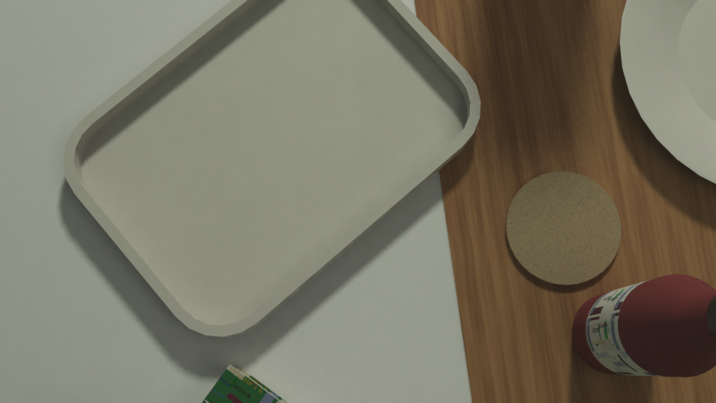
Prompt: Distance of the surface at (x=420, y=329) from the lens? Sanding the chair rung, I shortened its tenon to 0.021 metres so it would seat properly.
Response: Approx. 0.647 metres

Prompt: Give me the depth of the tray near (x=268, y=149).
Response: Approx. 0.668 metres

